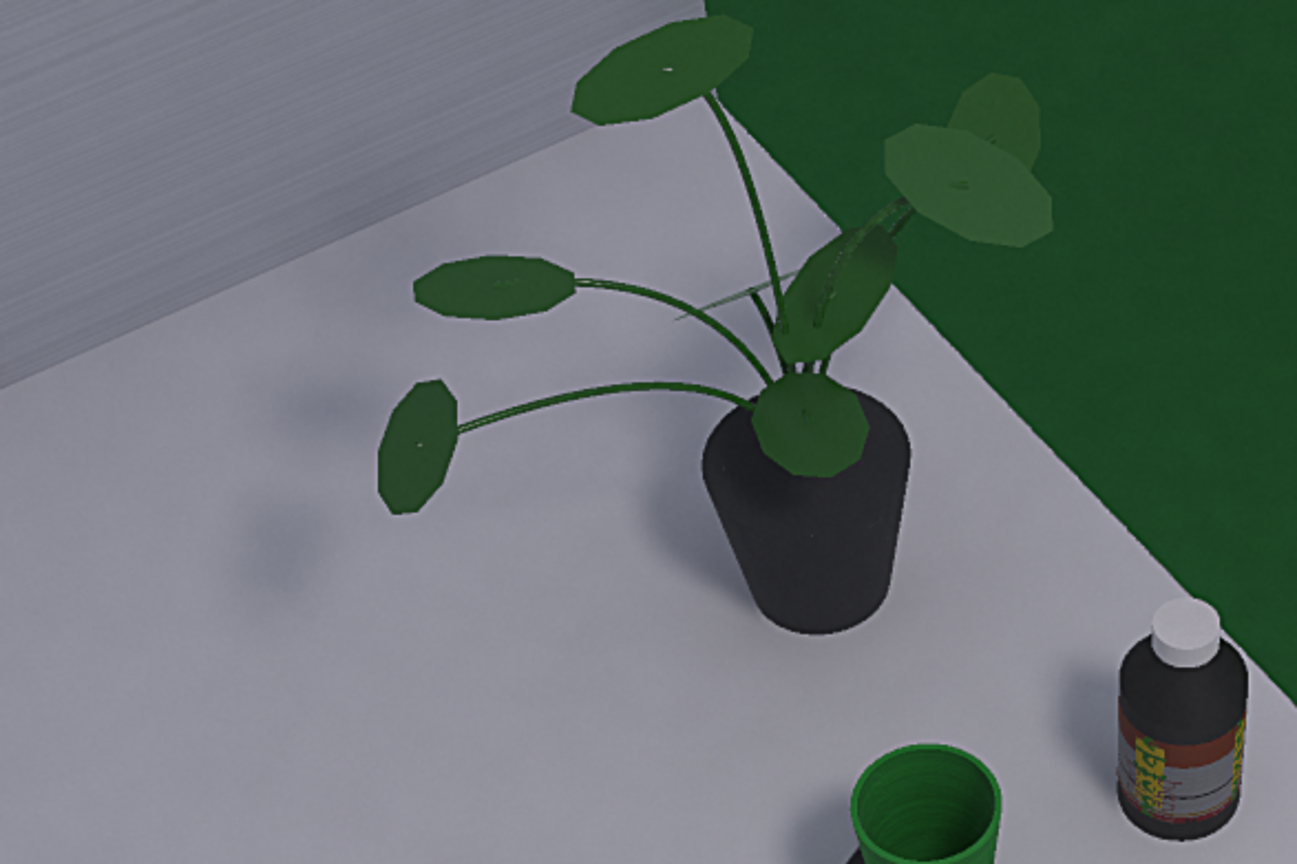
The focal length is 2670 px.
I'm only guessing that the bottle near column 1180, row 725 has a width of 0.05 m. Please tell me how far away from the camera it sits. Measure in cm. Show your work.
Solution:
Real size ~ 5.7 cm
Endpoints: (1119, 720), (1245, 720)
Size in pixels = 1245 - 1119 = 126 px
Depth = focal length * real size / size in pixels = 2670 * 5.7 / 126 = 120.8 cm
